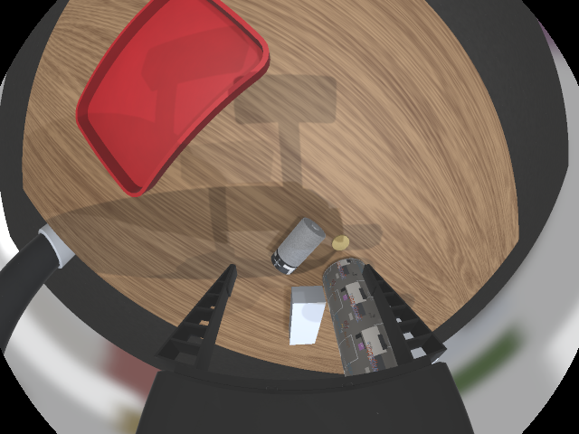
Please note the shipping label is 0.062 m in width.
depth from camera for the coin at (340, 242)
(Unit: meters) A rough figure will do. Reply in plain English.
The camera is separated from the coin at (340, 242) by 0.19 m.
